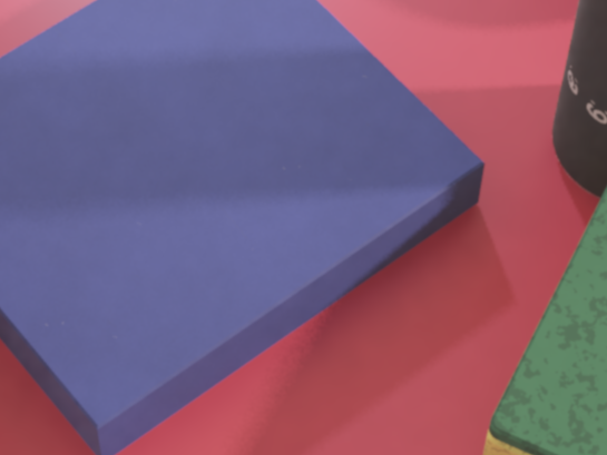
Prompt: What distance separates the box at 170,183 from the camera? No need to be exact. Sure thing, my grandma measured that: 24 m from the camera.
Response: That 24 m doesn't fit this picture. I'd estimate 24 in.

